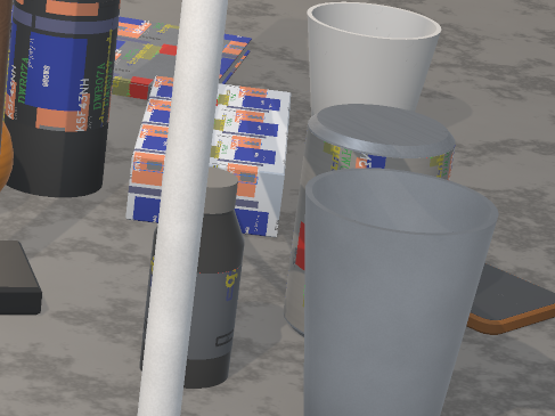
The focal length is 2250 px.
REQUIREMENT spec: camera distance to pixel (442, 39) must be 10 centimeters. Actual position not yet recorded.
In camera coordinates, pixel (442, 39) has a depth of 173 centimeters.
